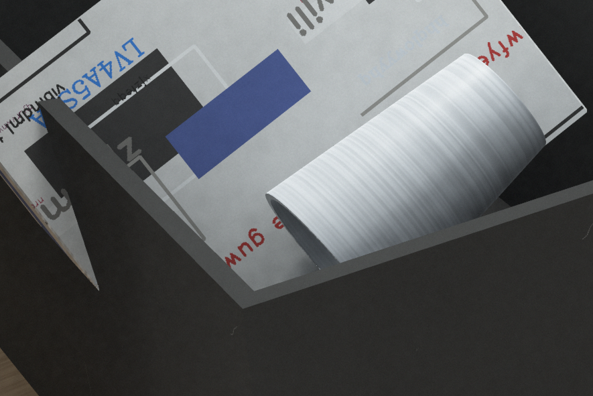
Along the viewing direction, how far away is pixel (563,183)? 1264 mm
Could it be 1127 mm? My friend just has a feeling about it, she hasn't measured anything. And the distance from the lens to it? 1264 mm
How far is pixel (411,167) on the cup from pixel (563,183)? 239 mm
